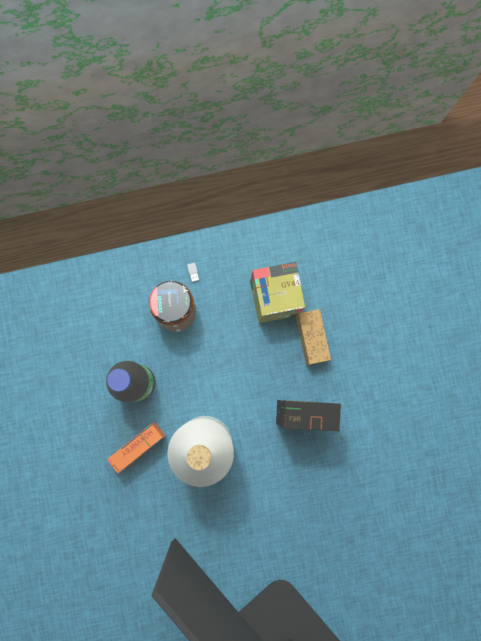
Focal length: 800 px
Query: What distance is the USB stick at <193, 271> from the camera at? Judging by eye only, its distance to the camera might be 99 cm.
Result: 131.3 cm
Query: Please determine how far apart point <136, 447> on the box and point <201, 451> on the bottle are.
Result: 26.1 cm
